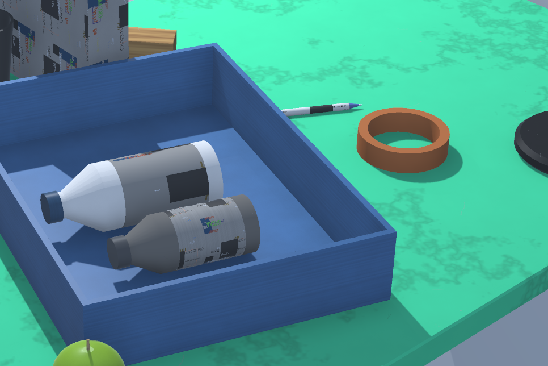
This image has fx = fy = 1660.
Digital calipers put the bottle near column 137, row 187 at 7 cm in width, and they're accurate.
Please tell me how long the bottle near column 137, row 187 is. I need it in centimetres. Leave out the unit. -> 19
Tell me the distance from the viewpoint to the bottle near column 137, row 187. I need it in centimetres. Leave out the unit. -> 170
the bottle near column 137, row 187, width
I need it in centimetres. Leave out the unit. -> 7
